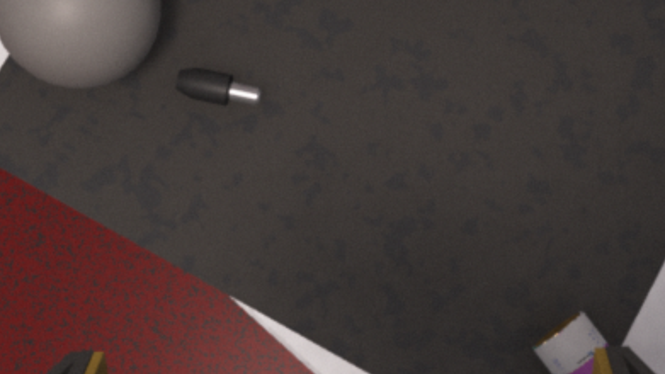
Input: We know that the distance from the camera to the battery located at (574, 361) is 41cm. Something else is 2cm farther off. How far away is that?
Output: 43cm
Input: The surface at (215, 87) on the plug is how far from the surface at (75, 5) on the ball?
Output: 7.1cm
